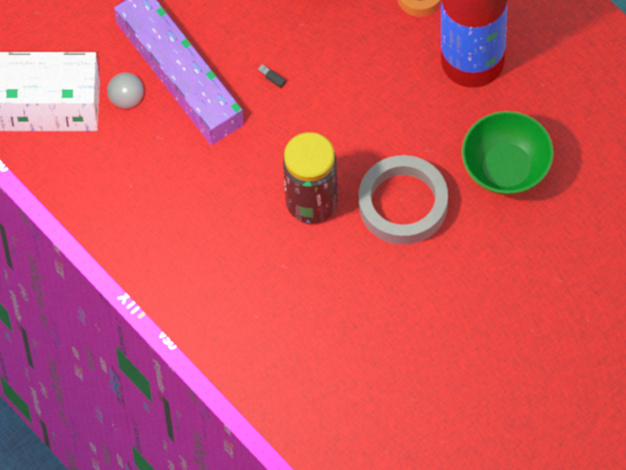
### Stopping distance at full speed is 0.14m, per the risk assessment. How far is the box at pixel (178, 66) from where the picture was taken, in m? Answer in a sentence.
The depth is 4.81m.

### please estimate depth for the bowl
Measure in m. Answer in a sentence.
I'd say 4.79m.

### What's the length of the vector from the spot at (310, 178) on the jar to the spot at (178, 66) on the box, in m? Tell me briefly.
About 0.26m apart.

